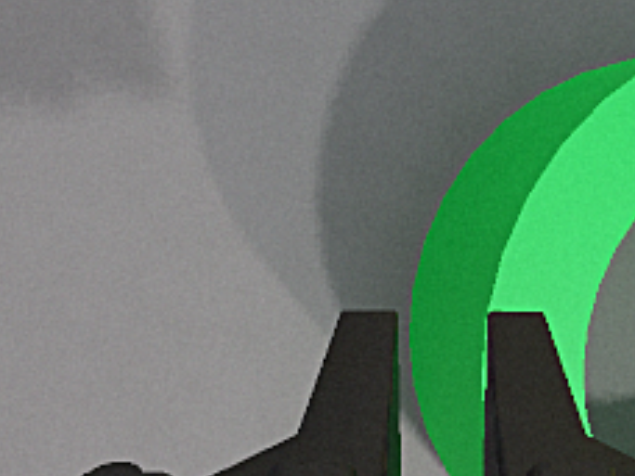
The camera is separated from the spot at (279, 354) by 203 millimetres.
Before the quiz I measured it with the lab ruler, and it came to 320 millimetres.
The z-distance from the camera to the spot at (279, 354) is 320 millimetres.
